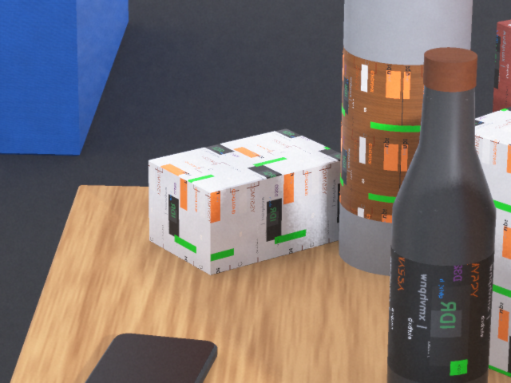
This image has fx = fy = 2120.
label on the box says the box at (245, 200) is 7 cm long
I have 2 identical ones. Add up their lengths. 14 cm.
